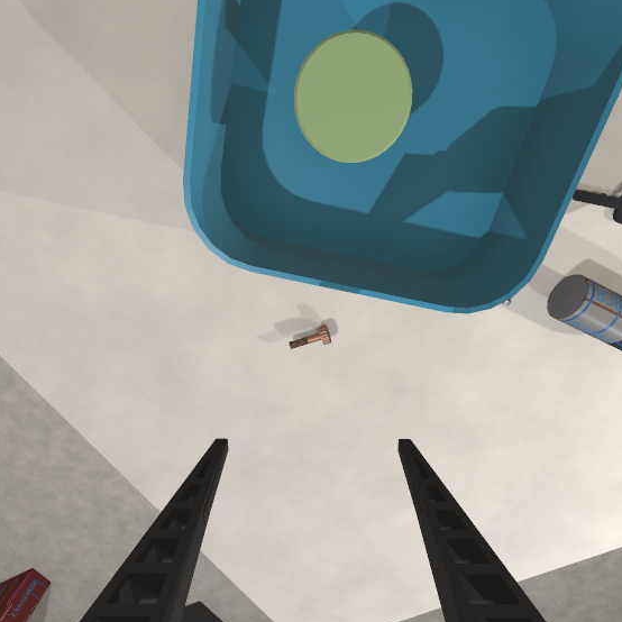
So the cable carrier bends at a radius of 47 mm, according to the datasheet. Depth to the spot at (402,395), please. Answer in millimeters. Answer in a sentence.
It's roughly 324 mm from the lens.
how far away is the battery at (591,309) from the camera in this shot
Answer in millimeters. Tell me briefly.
Roughly 256 mm.
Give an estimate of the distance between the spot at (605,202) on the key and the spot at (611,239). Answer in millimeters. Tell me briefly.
Close to 28 mm.
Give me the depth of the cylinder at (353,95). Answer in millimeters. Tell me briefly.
Roughly 187 mm from the viewpoint.
